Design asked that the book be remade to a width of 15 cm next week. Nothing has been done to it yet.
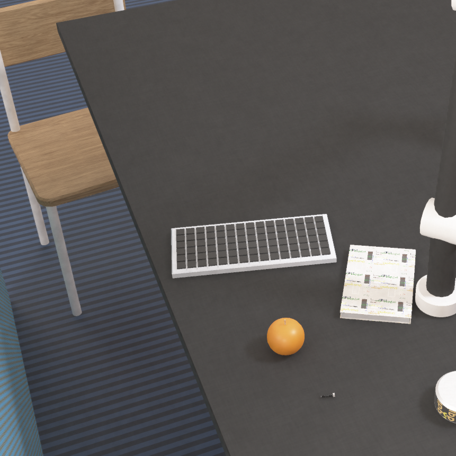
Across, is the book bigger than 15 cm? no
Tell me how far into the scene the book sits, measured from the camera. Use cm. about 167 cm
